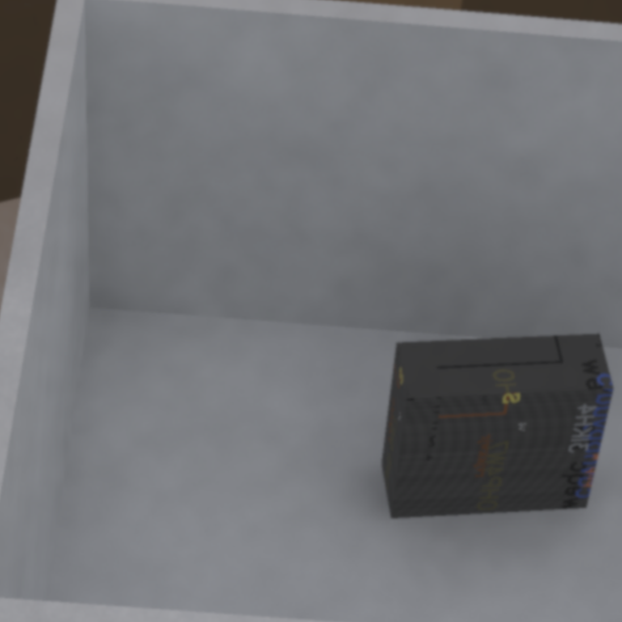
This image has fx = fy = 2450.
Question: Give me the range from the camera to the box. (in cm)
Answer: It's about 94.2 centimetres away.

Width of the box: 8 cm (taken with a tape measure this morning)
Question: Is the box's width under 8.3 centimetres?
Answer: Yes

